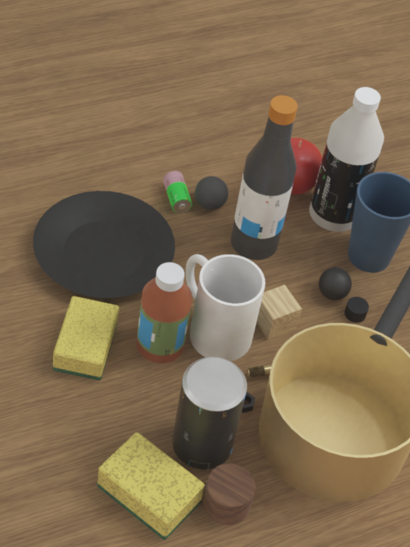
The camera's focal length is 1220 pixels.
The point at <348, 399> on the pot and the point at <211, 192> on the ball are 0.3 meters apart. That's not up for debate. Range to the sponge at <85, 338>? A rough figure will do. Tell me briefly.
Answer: The depth of the sponge at <85, 338> is 1.3 meters.
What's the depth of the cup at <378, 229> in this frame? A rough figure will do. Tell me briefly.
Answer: The scene depth at the cup at <378, 229> is 1.4 meters.
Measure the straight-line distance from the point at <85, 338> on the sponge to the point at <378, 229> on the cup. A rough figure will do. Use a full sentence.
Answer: The distance from the point at <85, 338> on the sponge to the point at <378, 229> on the cup is 0.3 meters.
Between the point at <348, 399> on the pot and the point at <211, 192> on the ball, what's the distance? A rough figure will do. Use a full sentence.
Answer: Measured in 3D, the distance from the point at <348, 399> on the pot to the point at <211, 192> on the ball is 0.3 meters.
